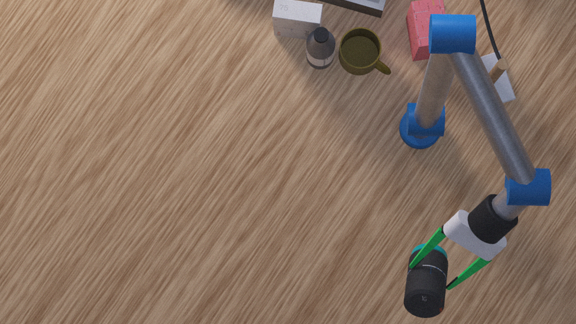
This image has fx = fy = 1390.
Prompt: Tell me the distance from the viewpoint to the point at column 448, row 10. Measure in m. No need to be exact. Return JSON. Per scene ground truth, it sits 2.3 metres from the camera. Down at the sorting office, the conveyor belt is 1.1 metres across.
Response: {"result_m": 2.3}

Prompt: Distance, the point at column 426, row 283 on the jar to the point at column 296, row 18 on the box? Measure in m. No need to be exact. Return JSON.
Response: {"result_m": 0.5}

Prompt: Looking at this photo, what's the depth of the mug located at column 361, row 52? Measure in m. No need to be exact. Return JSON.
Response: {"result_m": 2.3}

